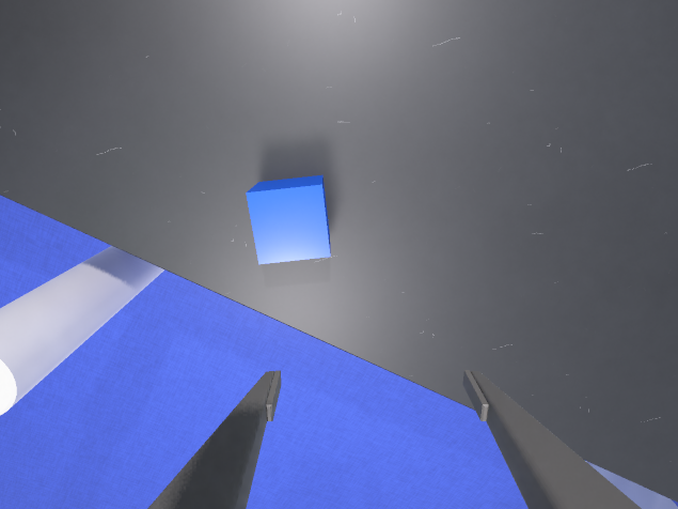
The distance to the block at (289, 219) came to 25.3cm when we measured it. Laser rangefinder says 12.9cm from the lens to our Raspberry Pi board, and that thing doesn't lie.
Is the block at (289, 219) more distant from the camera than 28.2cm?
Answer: no
